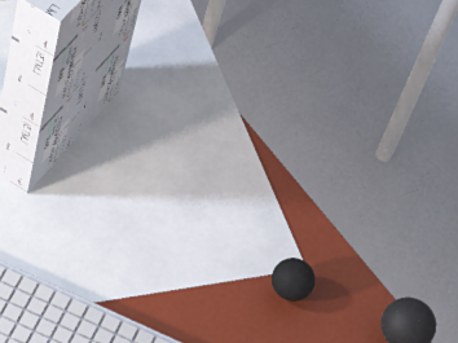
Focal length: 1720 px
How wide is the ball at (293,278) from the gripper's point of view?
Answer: 0.04 metres
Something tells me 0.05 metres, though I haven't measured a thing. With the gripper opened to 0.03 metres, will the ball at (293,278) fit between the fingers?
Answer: No
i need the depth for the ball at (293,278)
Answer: 1.81 metres
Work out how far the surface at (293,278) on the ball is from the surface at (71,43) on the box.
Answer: 0.35 metres
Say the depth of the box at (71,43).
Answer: 1.76 metres
